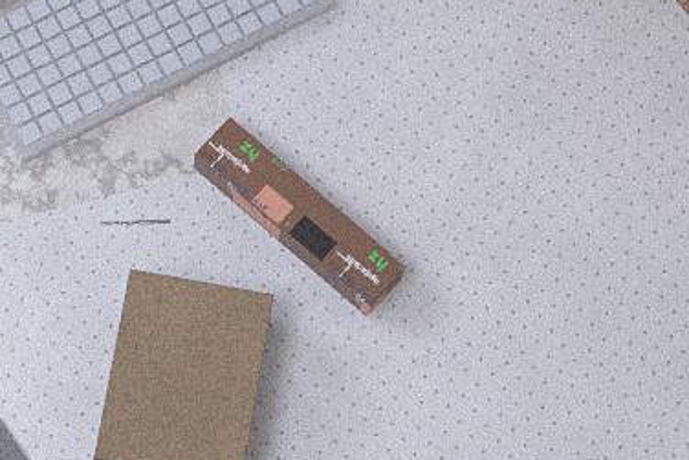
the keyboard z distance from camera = 2.21 meters
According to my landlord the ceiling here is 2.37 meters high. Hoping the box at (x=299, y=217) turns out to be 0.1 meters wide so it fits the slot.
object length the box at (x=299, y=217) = 0.19 meters
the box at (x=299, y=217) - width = 0.05 meters
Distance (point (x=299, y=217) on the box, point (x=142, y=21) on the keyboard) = 0.22 meters
